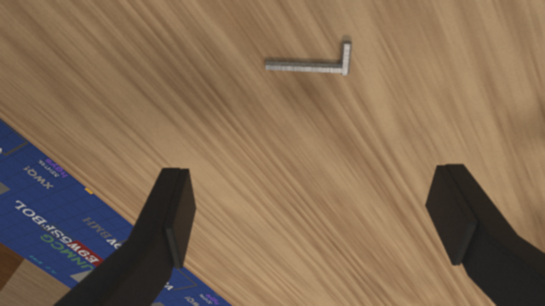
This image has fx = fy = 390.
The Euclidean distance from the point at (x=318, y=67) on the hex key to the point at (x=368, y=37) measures 2.3cm.
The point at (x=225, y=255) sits 27.4cm from the camera.
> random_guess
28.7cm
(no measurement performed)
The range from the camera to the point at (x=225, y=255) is 27.4cm.
